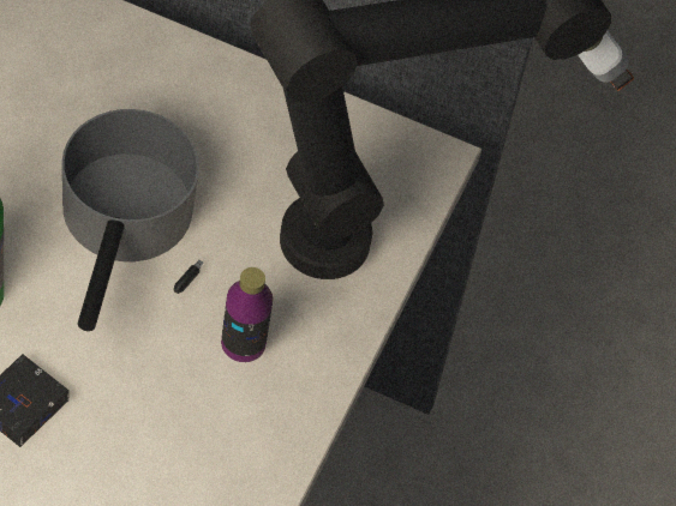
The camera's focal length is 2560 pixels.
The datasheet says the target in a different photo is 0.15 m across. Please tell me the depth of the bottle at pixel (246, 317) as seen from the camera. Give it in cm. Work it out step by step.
Physical size ~ 5.4 cm
Endpoints: (224, 311), (269, 317)
Size in the image = sqrt((269 - 224)**2 + (317 - 311)**2) = 45 px
Distance = focal length * physical size / size in the image = 2560 * 5.4 / 45 = 307.2 cm
